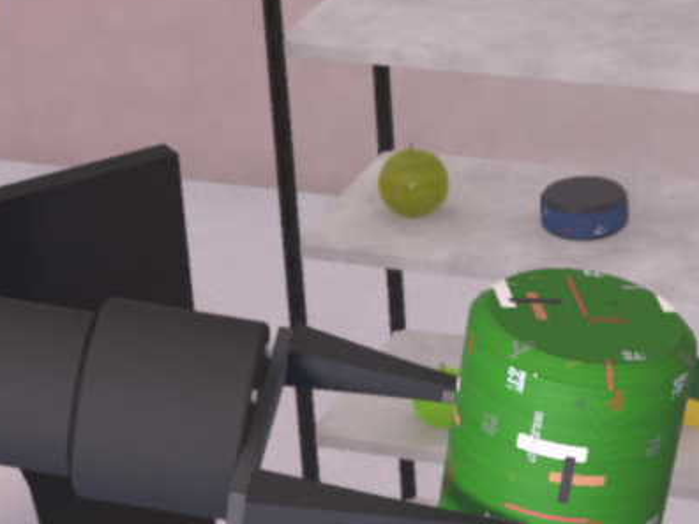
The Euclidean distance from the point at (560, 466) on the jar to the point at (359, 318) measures 303.7 cm.
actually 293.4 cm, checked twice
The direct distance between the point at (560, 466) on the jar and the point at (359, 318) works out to 293.4 cm.
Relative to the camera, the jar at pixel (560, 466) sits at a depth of 86.4 cm.
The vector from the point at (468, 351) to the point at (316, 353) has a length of 8.6 cm.
